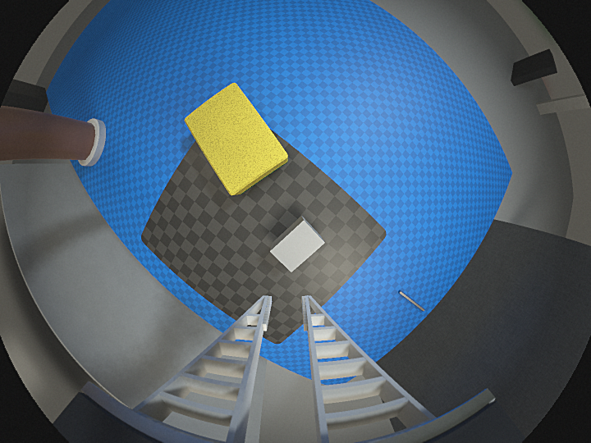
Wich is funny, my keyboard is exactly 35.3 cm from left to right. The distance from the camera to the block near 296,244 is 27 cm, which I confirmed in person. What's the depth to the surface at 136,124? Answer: 26.9 cm
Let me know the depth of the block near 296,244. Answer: 27 cm
